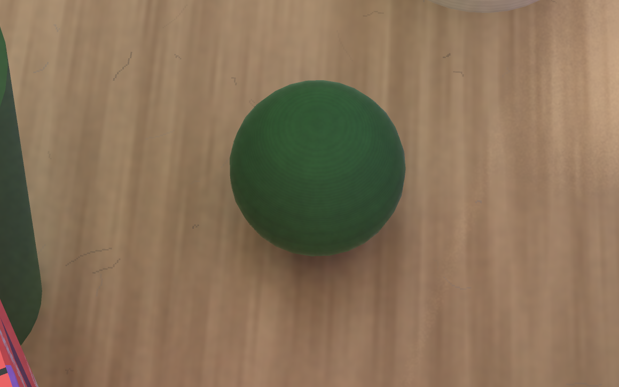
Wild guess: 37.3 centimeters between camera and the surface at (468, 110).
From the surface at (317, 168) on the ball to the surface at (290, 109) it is 1.8 centimeters.
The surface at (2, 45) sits 32.3 centimeters from the camera.
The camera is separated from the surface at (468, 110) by 44.6 centimeters.
